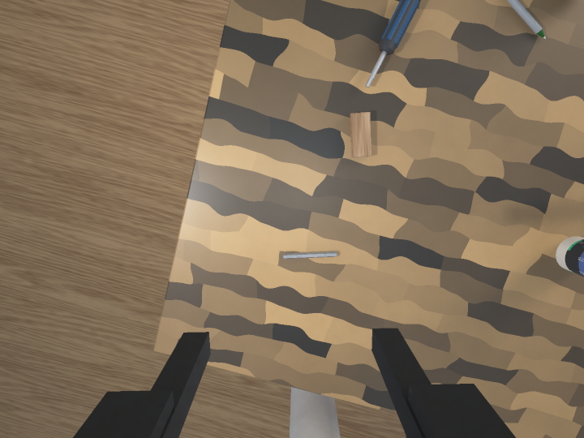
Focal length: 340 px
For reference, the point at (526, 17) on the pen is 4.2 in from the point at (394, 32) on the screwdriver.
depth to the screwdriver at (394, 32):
10.4 in
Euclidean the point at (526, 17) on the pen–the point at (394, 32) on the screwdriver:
4.2 in
